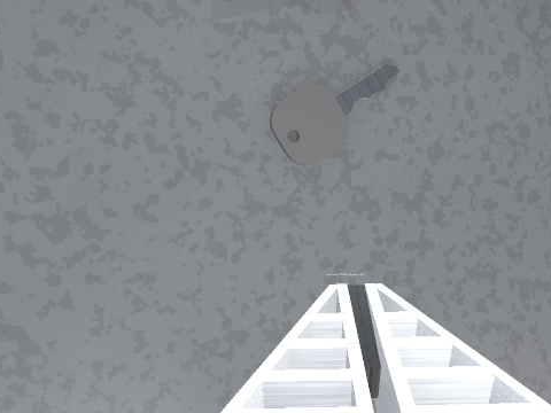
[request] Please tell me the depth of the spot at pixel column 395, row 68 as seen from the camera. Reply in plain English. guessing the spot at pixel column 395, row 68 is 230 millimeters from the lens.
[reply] Its depth is about 168 millimeters.
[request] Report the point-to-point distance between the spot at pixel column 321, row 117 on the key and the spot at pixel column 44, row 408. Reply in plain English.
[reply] ~122 millimeters
